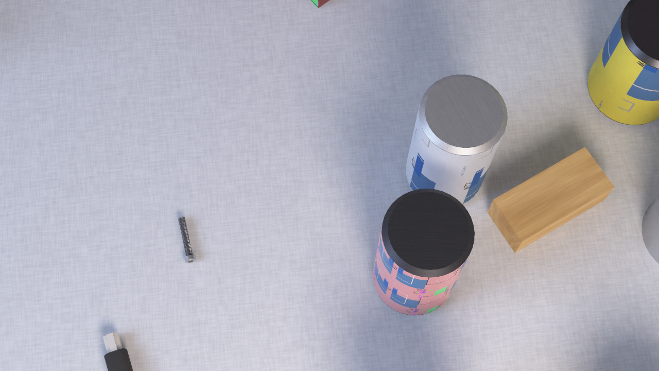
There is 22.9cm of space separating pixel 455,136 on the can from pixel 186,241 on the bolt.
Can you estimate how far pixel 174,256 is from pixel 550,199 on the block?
29.4cm

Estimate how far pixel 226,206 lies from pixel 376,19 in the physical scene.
21cm

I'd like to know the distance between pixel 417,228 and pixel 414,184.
11.9cm

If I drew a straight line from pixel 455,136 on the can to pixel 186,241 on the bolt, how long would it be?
22.9cm

